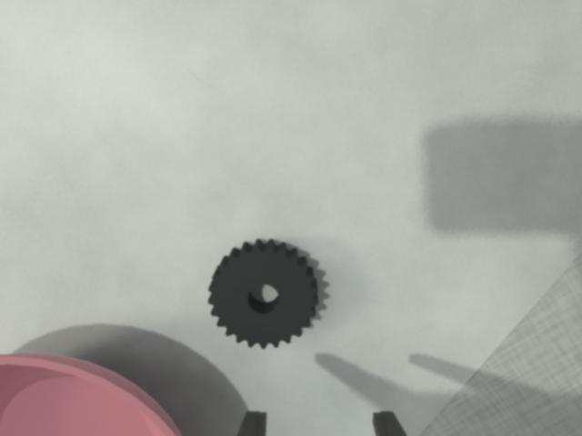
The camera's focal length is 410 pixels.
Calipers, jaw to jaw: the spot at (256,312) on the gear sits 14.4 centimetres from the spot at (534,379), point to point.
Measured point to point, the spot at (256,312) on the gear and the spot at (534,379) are 14.4 centimetres apart.
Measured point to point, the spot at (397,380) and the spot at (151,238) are 13.9 centimetres apart.
